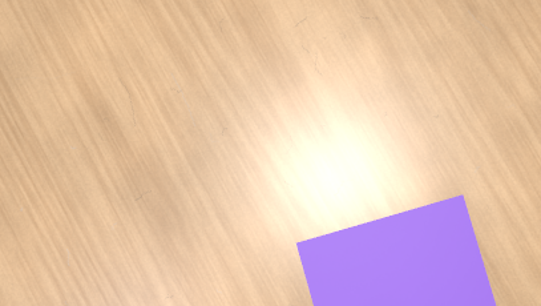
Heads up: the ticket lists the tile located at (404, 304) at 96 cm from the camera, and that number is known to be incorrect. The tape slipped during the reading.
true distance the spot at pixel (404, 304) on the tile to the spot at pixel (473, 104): 6.8 cm.
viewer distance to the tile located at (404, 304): 18.4 cm.
